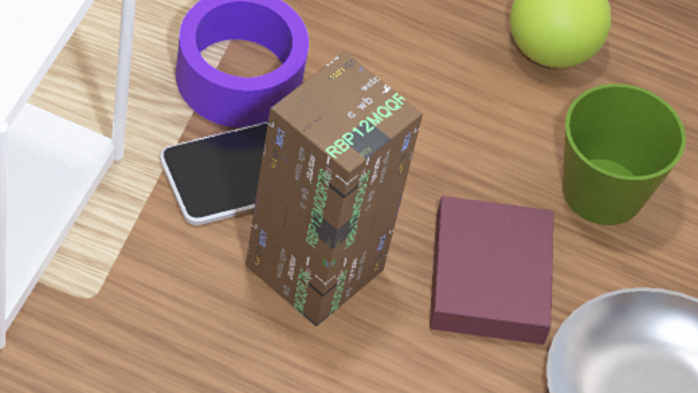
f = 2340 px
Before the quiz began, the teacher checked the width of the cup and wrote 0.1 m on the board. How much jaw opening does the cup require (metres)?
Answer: 0.1 m
